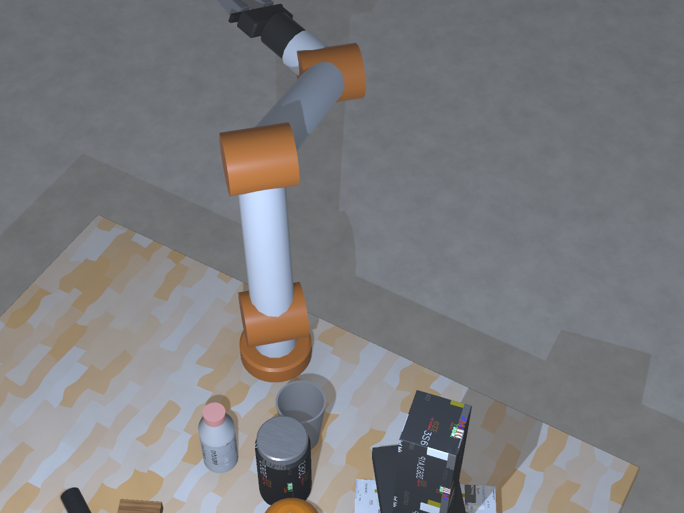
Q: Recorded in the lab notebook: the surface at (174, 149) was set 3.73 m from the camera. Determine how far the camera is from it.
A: 3.73 m
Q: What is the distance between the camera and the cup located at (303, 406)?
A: 2.07 m
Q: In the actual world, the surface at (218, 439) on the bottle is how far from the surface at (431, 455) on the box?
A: 0.45 m
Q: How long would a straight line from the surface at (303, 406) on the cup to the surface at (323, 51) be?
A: 0.66 m
